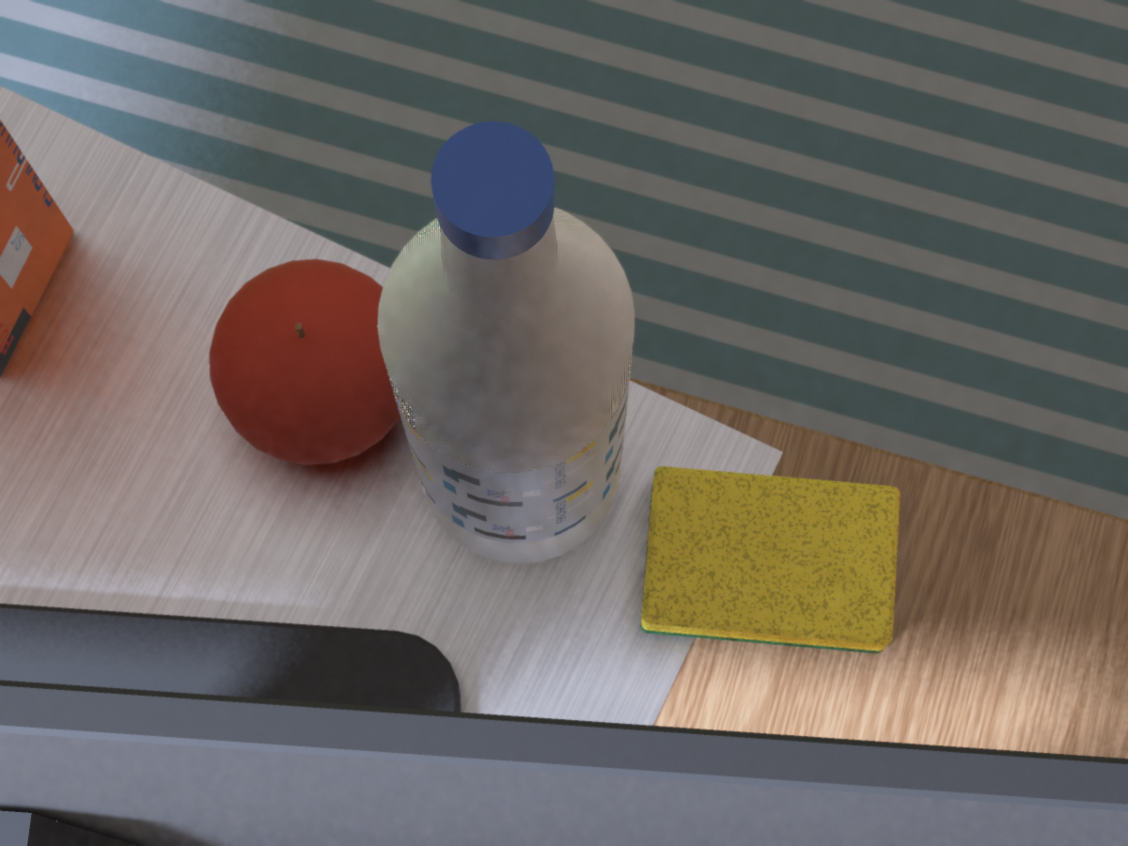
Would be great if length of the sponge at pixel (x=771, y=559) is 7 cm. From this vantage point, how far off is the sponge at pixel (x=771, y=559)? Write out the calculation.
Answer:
Actual size ≈ 9.0 cm
Edges: (647, 549), (895, 570)
Size in pixels = sqrt((895 - 647)^2 + (570 - 549)^2) = 249 px
Focal length ≈ 2150 px
Distance = focal length * actual size / size in pixels = 2150 * 9.0 / 249 = 77.7 cm
